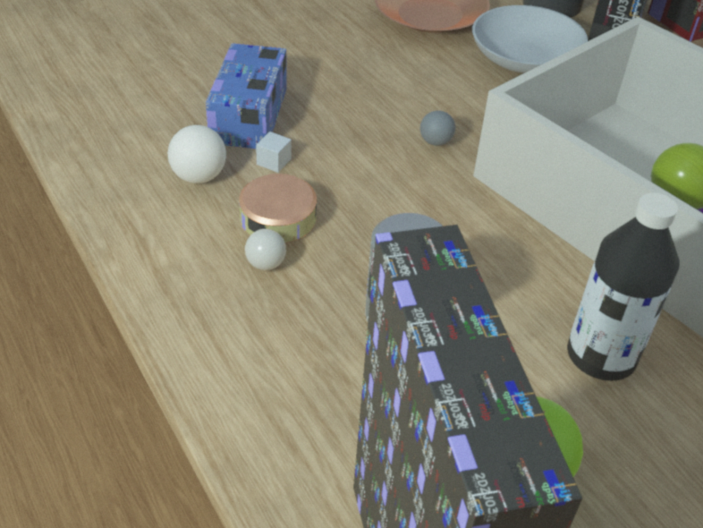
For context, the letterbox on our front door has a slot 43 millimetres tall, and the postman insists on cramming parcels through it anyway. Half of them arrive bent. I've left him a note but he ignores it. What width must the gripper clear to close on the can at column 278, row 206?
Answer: Just about 82 millimetres.
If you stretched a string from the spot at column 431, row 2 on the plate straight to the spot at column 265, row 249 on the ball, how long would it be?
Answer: I'd say 612 millimetres.
